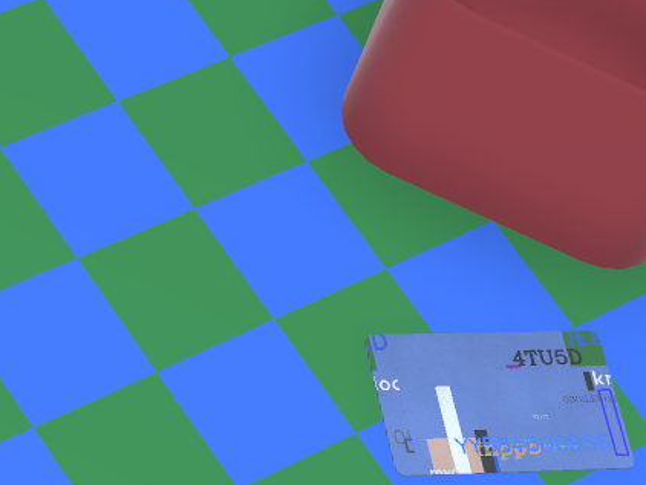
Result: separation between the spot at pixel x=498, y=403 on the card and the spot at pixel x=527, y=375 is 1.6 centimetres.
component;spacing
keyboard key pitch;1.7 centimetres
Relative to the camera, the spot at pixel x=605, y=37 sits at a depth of 113.3 centimetres.
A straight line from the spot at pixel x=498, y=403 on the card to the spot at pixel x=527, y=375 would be 1.6 centimetres long.
